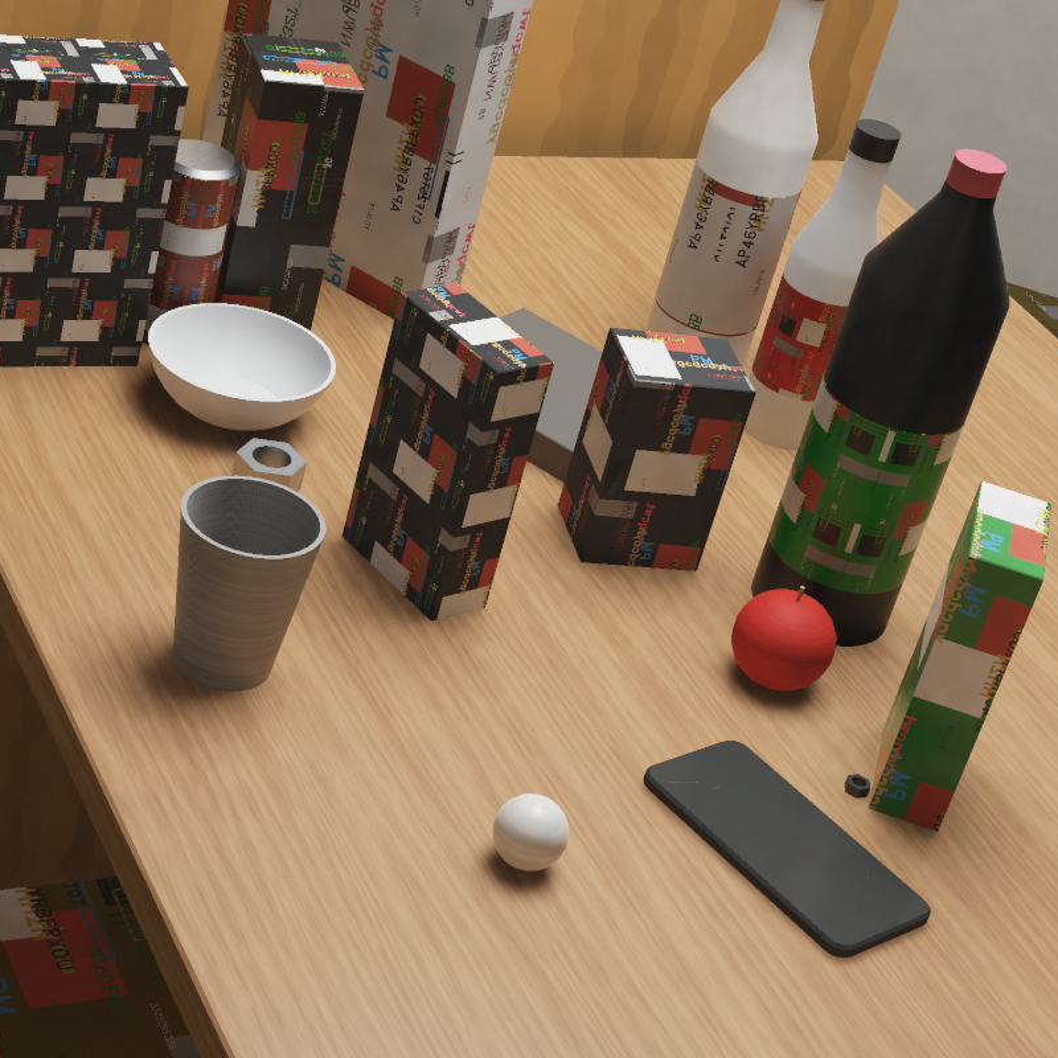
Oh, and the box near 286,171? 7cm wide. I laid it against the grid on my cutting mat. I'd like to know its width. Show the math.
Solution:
True size ≈ 7.0 cm (your figure)
No estimate is needed, so the answer is 7.0 cm.
